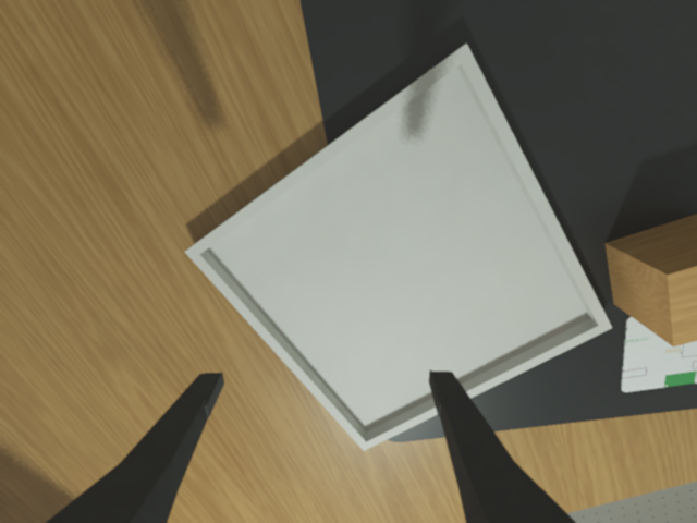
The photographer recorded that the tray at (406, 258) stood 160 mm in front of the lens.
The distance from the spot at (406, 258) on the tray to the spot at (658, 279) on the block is 90 mm.
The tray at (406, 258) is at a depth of 160 mm.
